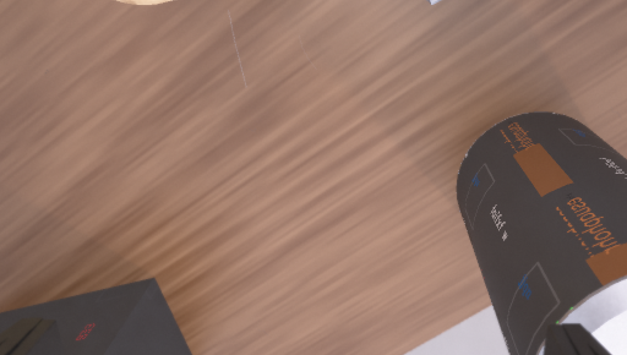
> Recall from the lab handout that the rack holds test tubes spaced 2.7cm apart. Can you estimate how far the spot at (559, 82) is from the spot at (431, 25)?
Roughly 5.8cm.
